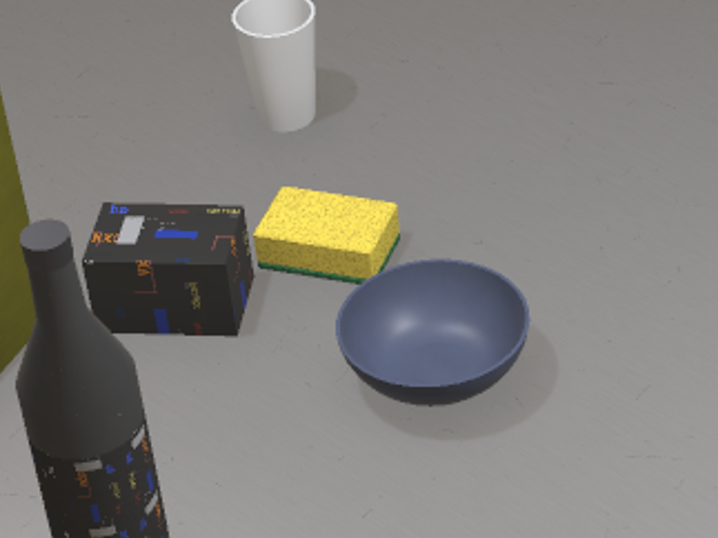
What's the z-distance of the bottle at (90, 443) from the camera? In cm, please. The camera is 152cm from the bottle at (90, 443).
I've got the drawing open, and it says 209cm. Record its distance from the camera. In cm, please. It's 209cm, as stated.
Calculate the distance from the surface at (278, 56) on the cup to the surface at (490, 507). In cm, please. Straight line: 66cm.
